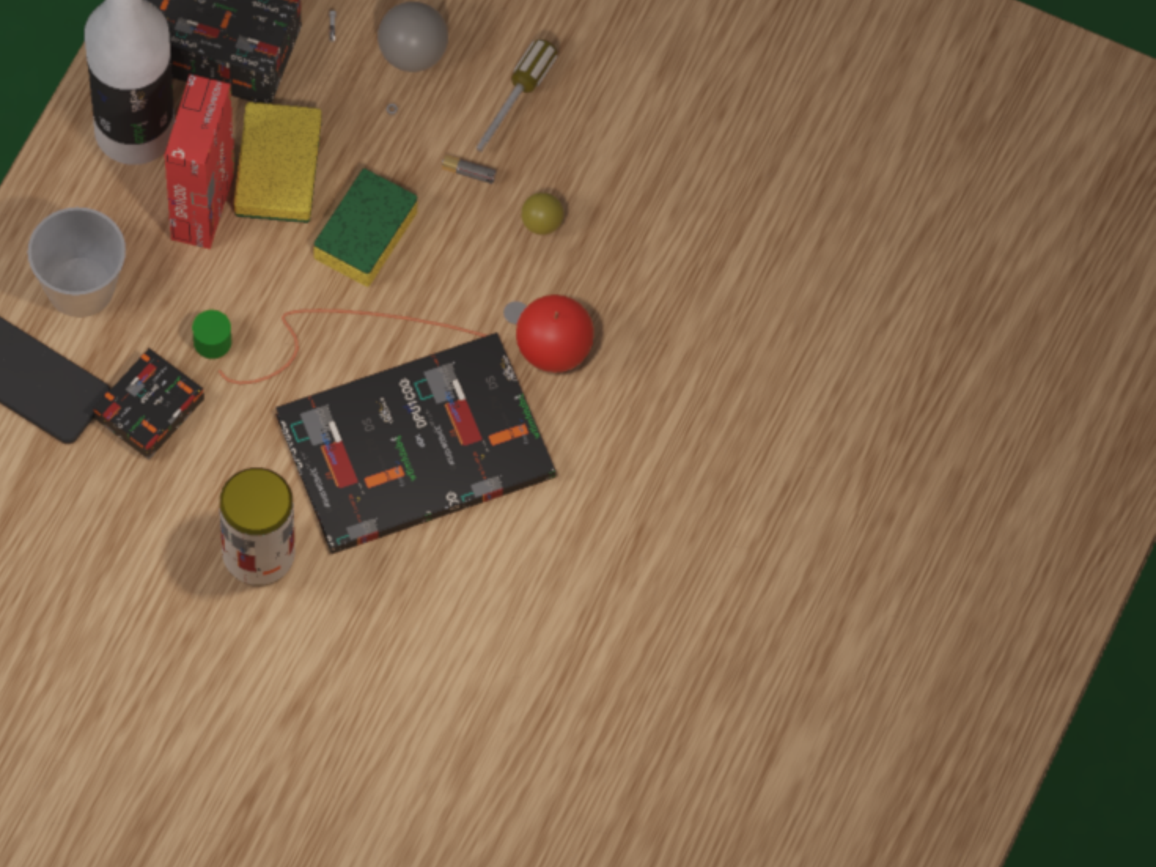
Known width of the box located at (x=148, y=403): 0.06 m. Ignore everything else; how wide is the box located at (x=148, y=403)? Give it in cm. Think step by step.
Real size: about 6.0 cm (as stated)
No estimate is needed, so the answer is 6.0 cm.
